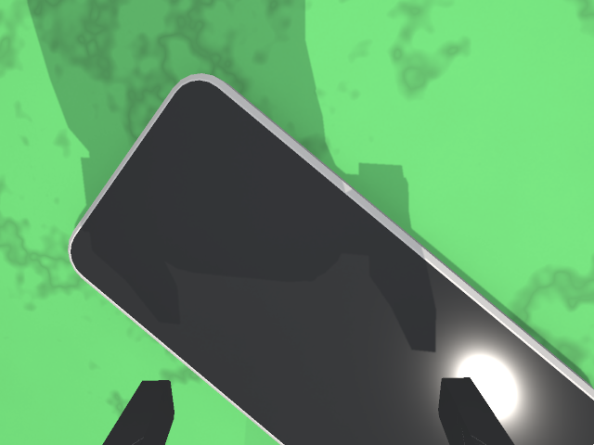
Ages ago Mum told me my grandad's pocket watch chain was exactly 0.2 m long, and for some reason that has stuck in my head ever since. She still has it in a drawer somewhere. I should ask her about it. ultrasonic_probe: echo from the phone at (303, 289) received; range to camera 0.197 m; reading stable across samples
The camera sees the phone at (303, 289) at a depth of 0.197 m.
